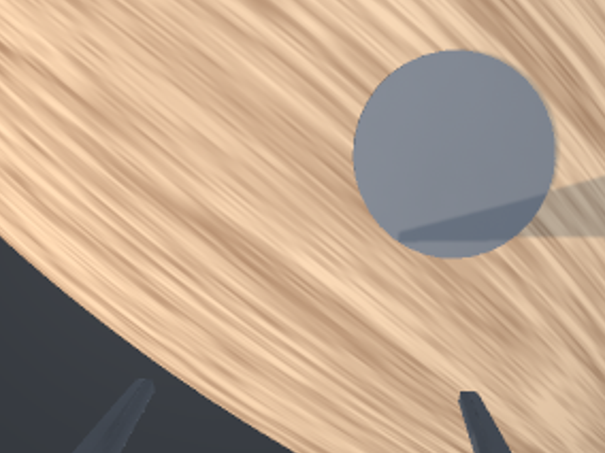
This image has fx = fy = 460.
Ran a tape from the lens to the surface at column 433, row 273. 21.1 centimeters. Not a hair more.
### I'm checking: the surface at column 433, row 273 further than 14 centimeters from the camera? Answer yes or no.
Yes.

